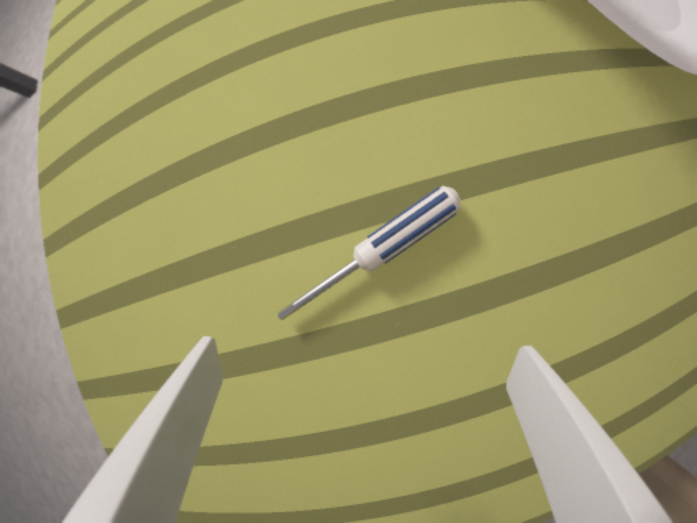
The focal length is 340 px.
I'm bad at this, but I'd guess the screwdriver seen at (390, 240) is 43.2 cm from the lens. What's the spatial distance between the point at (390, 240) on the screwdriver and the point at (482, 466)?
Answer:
13.8 cm
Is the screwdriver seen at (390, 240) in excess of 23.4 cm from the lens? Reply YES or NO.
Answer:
NO
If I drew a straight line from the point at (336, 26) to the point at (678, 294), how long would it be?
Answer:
26.4 cm
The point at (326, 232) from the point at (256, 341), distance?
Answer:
6.7 cm
